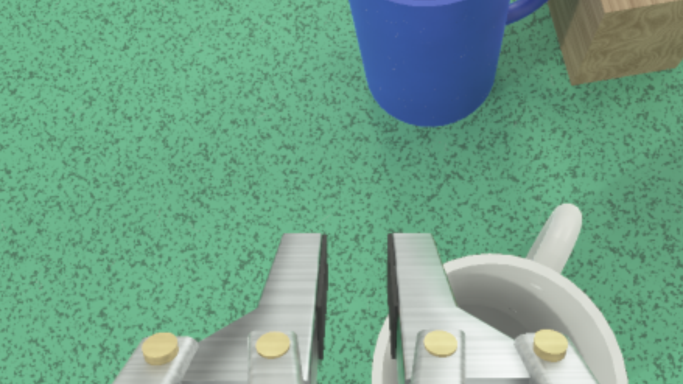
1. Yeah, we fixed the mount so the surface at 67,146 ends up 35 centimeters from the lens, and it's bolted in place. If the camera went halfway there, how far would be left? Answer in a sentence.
That comes to 17.5 centimeters.
